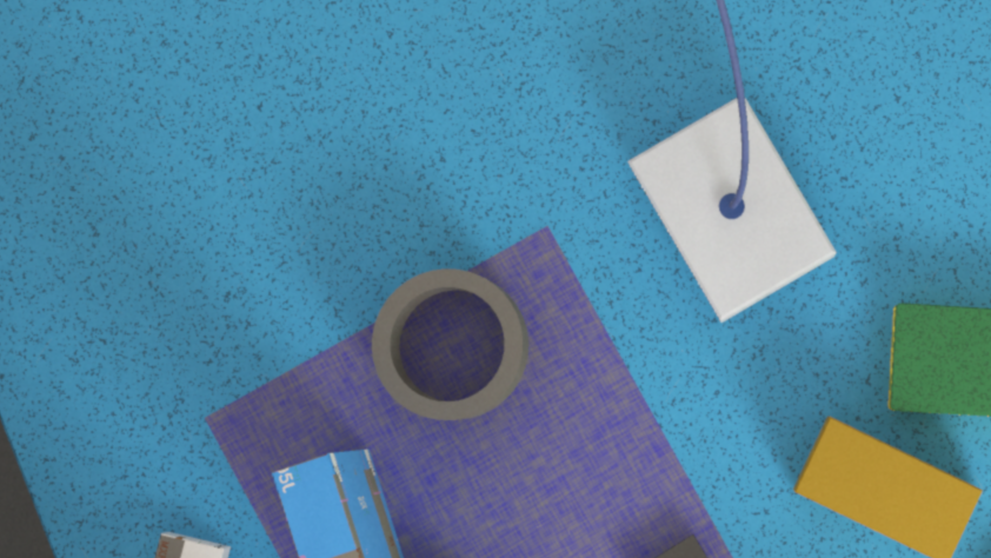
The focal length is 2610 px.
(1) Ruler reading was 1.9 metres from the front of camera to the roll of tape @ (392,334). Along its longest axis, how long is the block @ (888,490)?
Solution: 0.12 metres.
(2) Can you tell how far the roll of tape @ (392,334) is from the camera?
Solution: 1.9 metres.
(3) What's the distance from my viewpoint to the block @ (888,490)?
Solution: 1.87 metres.
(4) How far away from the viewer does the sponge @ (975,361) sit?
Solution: 1.91 metres.
